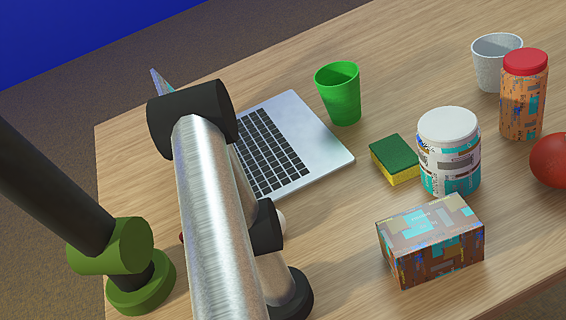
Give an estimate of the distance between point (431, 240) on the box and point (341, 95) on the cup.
14.3 in.
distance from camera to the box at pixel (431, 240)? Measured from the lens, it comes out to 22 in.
22 in.
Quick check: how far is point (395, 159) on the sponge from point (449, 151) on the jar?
5 in.
